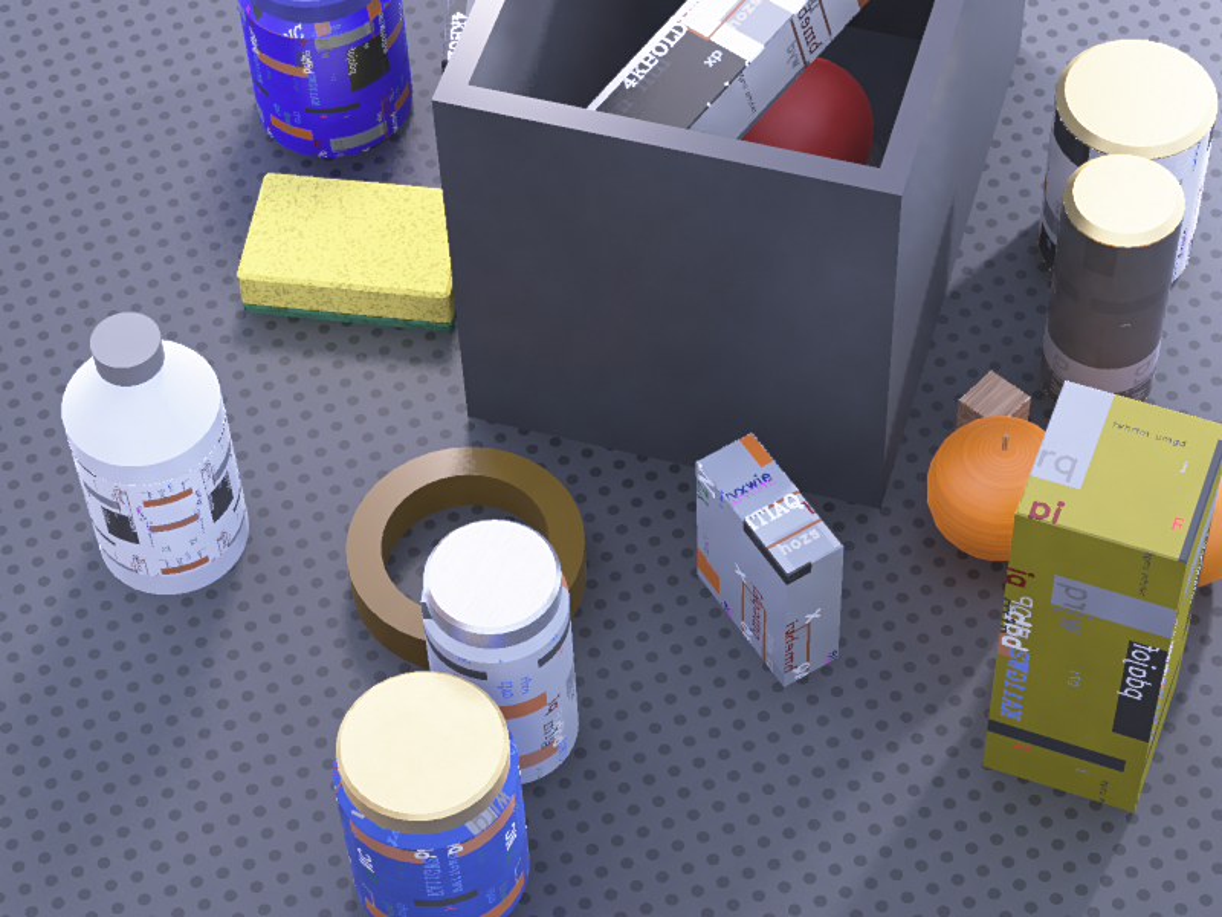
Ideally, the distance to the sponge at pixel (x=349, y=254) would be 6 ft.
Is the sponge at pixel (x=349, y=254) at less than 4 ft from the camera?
no
